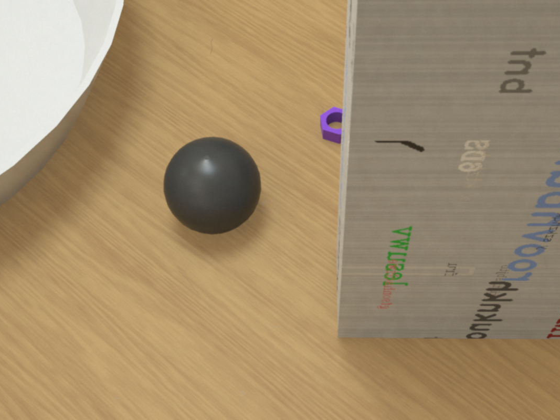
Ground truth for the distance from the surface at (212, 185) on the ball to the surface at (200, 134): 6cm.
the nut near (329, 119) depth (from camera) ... 33.1cm
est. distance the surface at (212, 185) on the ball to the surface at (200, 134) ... 6cm
